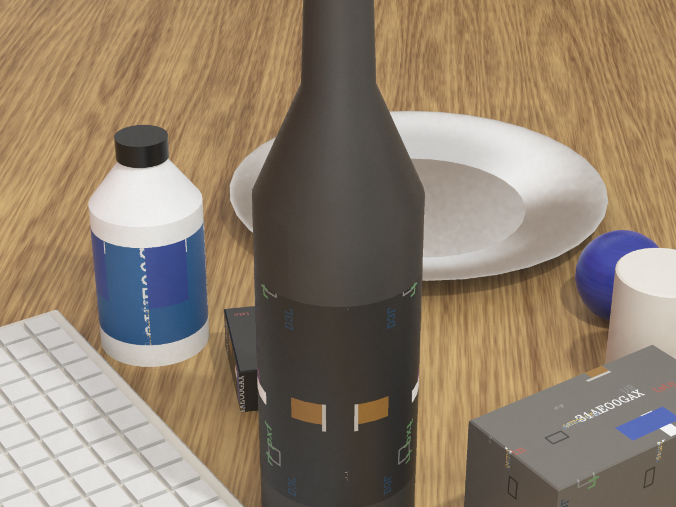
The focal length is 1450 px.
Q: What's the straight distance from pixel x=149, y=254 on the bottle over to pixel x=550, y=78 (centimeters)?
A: Roughly 53.6 centimetres.
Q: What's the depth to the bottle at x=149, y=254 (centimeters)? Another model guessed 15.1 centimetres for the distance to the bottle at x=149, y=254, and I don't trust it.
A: The depth is 81.4 centimetres.
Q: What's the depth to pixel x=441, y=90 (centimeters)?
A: I'd estimate 121.4 centimetres.
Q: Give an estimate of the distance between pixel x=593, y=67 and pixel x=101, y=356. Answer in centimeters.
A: Close to 59.8 centimetres.
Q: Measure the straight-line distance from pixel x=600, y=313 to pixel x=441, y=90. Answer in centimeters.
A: They're about 38.5 centimetres apart.
